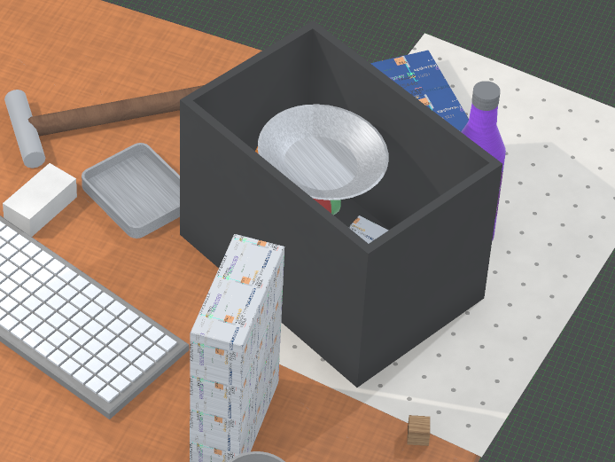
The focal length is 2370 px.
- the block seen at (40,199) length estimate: 0.09 m.
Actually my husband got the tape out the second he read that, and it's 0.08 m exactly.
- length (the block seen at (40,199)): 0.08 m.
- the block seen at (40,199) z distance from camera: 2.46 m.
